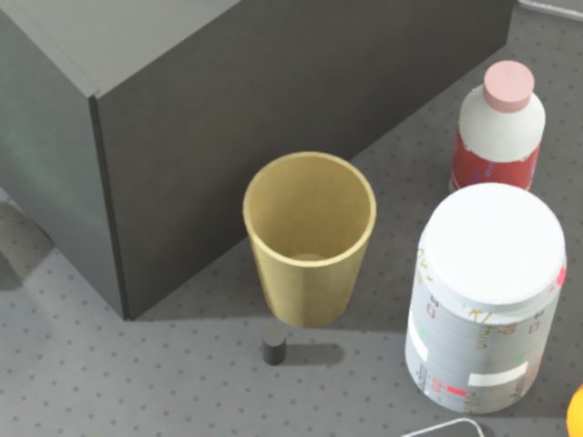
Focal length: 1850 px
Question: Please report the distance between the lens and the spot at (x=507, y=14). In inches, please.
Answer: Estimated at 49.5 inches.

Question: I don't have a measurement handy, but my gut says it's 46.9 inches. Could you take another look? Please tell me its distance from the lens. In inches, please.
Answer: 49.5 inches, roughly.

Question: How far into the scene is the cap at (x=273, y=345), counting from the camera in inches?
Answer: Somewhere near 45 inches.

